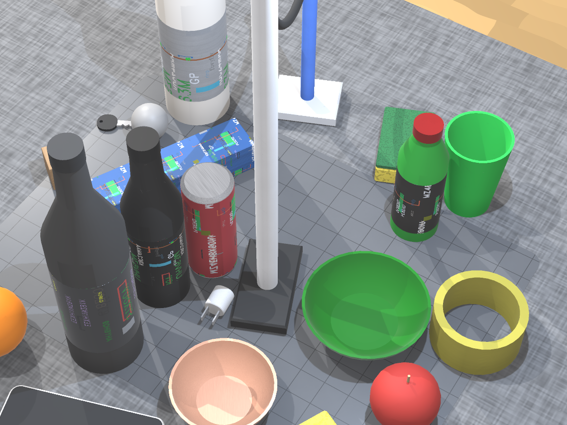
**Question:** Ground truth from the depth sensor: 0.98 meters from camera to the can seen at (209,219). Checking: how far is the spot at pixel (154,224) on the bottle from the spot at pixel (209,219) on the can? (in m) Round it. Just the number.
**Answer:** 0.06

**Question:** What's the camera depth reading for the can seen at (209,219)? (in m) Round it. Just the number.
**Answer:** 0.98

